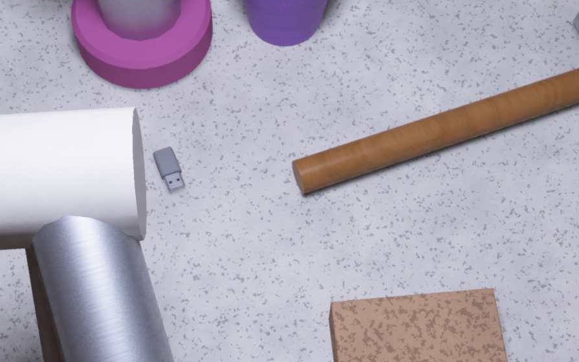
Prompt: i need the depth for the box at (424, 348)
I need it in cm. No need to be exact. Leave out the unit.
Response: 69

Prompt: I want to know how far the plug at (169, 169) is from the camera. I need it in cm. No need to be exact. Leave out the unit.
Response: 77

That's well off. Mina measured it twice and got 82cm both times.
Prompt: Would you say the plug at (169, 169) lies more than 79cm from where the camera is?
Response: Yes

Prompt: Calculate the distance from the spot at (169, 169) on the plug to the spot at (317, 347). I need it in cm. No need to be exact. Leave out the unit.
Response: 18

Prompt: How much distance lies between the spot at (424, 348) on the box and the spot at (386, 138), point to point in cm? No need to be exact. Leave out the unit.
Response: 17

